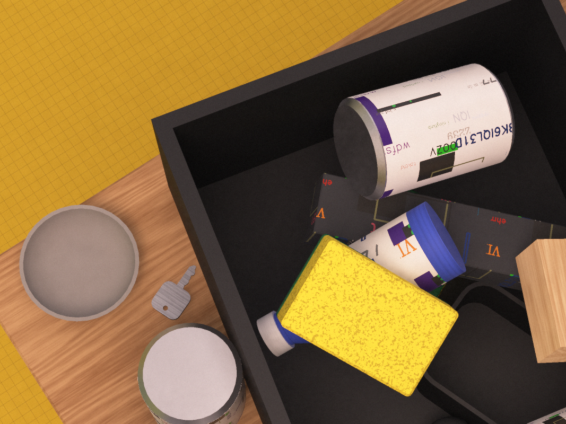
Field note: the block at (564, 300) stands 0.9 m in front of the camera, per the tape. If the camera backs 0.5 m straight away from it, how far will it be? 1.4 m
